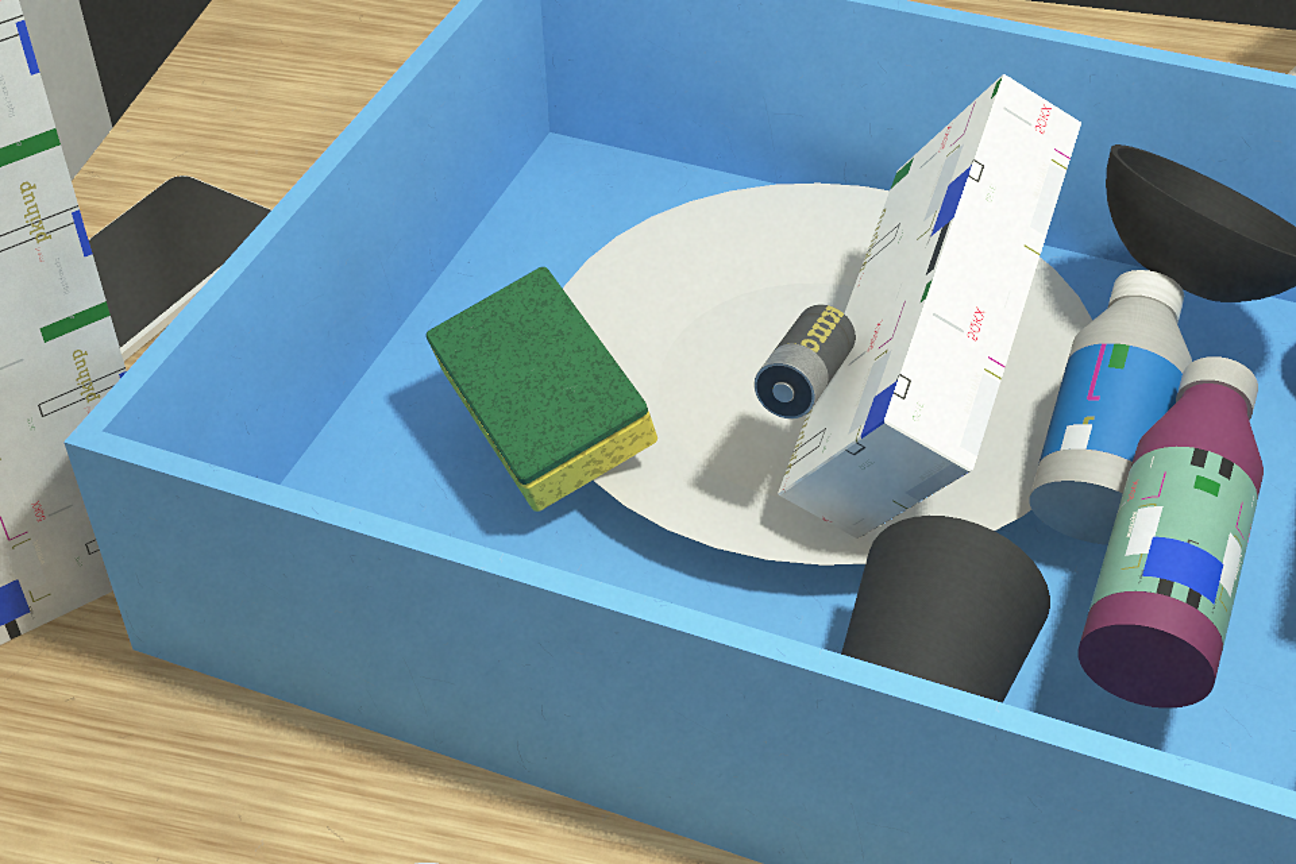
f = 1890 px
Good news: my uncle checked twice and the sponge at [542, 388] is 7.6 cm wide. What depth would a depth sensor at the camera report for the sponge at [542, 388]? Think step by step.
Physical size: about 7.6 cm, as given
Endpoints: (480, 426), (604, 345)
Size in pixels = sqrt((604 - 480)^2 + (426 - 345)^2) = 148 px
Depth = focal length * physical size / size in pixels = 1890 * 7.6 / 148 = 97.1 cm
